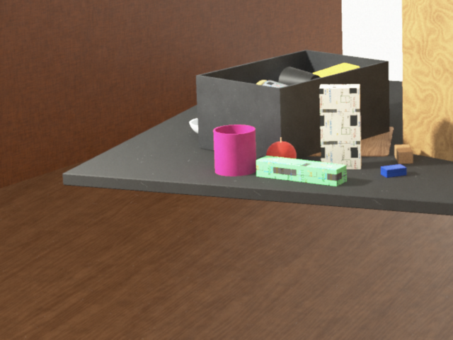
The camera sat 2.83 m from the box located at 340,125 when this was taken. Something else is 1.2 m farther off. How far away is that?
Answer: 4.03 m.
